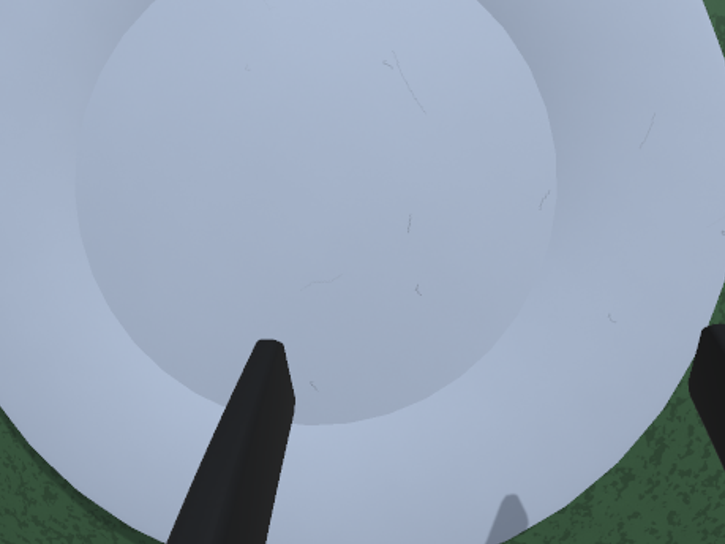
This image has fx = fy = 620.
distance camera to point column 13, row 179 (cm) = 15.5
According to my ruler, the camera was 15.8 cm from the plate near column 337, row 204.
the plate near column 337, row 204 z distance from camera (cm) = 15.8
